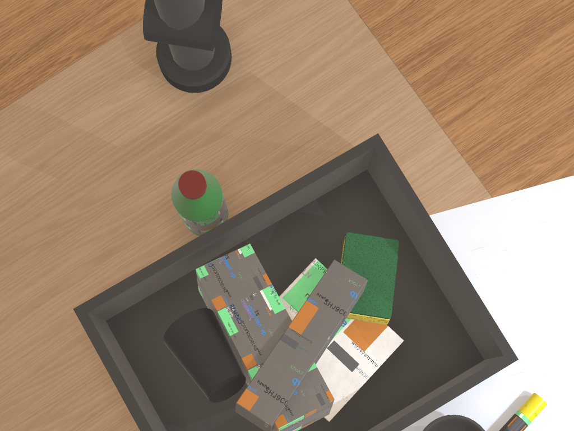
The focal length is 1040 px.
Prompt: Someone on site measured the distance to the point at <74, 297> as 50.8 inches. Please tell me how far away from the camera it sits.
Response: 50.8 inches

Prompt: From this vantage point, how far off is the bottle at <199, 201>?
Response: 45.3 inches

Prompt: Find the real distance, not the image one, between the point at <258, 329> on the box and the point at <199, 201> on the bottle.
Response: 6.1 inches

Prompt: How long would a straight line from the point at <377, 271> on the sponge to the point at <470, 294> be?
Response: 4.5 inches

